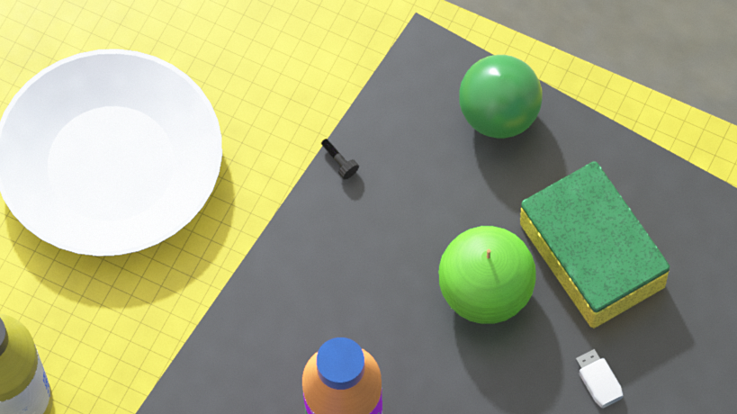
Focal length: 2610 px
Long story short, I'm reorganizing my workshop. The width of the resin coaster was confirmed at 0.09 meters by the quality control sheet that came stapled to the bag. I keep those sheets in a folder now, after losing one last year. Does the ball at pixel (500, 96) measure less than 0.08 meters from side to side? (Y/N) Y
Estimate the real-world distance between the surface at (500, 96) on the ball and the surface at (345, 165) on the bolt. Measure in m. 0.12
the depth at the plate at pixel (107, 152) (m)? 1.79
